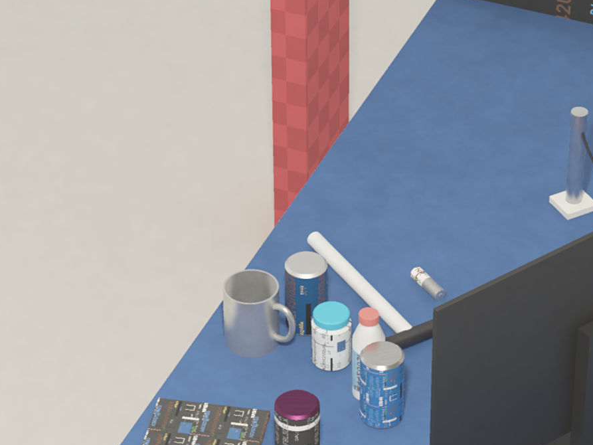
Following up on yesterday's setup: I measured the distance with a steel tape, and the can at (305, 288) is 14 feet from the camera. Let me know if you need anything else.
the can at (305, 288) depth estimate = 14 feet.
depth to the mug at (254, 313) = 14 feet.
